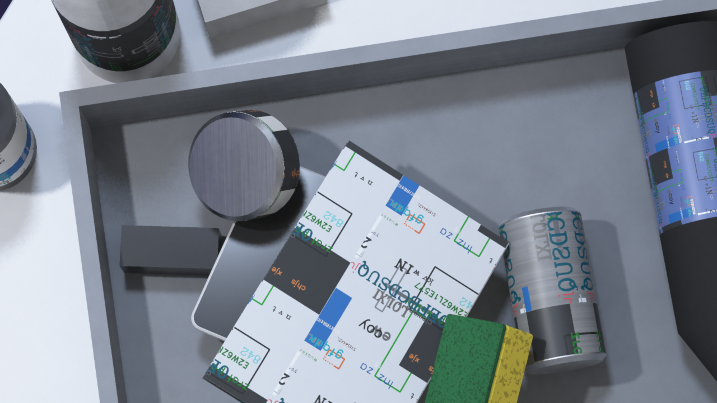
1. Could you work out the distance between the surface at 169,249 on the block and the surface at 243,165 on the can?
Roughly 0.1 m
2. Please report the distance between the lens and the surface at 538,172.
Roughly 1.77 m
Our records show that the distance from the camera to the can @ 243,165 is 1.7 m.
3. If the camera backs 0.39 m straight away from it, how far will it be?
2.09 m
